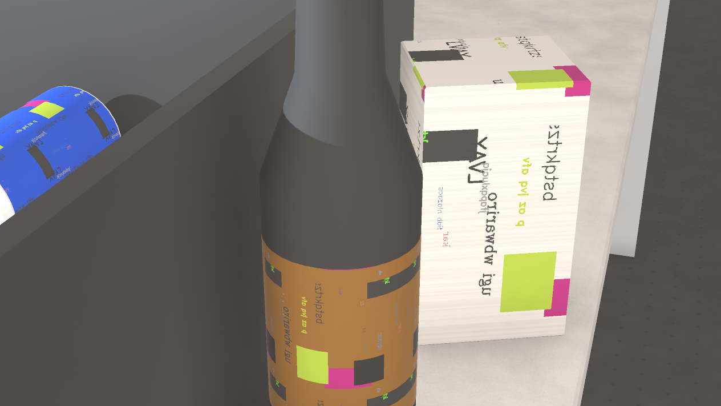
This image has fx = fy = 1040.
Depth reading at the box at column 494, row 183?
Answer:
0.487 metres.
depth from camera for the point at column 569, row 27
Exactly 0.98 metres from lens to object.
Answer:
0.98 metres.
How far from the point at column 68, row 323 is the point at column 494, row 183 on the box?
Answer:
0.238 metres.
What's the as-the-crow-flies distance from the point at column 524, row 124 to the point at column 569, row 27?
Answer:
0.545 metres.
